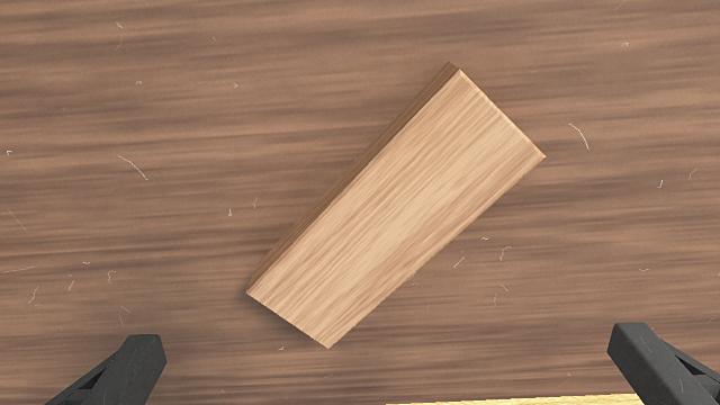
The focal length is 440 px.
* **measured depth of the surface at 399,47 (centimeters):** 15.3
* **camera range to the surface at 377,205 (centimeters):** 15.2
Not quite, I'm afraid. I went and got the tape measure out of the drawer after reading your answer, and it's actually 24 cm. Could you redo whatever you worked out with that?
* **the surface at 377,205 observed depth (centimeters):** 24
